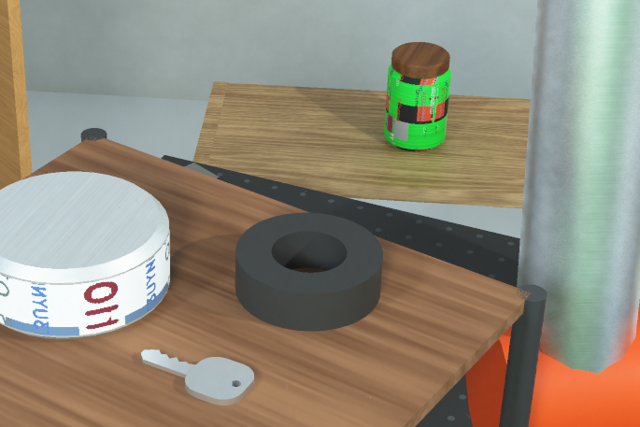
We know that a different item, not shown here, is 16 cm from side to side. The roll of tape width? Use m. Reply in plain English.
The physical width of the roll of tape comes out to 0.061 meters.
